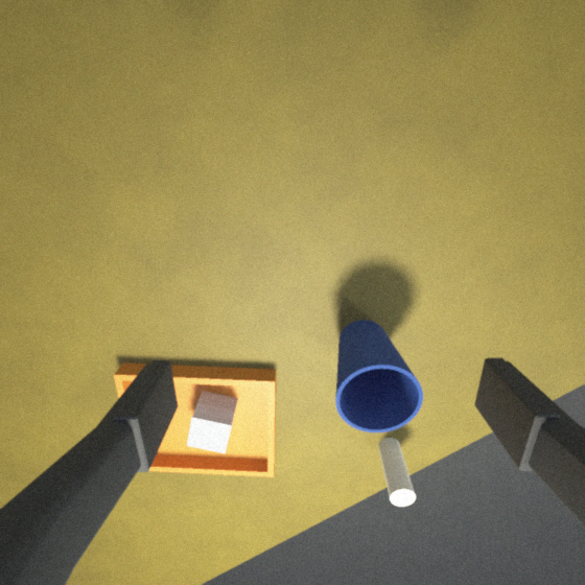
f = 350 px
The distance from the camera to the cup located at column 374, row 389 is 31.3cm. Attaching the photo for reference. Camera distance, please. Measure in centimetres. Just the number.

31.3

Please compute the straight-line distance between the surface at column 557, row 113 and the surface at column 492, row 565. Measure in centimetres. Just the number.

189.1

